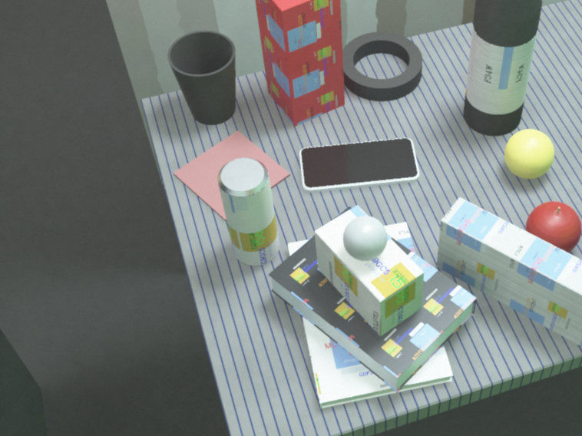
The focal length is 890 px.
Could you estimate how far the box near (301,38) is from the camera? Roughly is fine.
104 centimeters

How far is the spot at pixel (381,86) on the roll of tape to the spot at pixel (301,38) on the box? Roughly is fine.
15 centimeters

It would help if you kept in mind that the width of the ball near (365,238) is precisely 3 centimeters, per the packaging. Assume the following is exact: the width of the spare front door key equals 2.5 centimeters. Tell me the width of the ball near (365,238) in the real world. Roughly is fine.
3 centimeters

